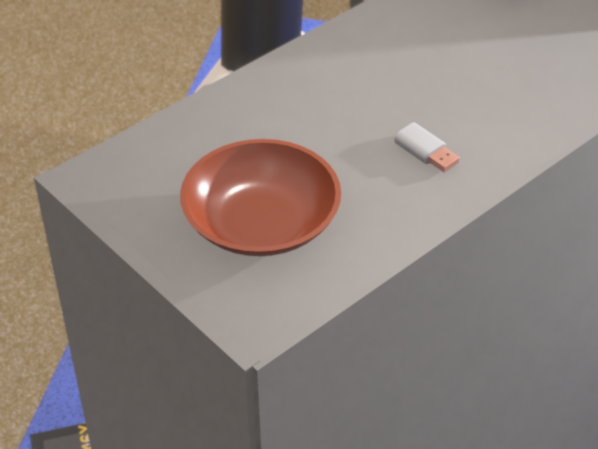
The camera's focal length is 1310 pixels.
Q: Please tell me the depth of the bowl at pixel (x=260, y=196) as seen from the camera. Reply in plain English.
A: About 0.69 meters.
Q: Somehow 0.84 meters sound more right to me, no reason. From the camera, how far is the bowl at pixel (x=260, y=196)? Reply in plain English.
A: The depth is 0.69 meters.
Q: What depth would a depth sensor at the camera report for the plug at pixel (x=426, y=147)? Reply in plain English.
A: Close to 0.716 meters.
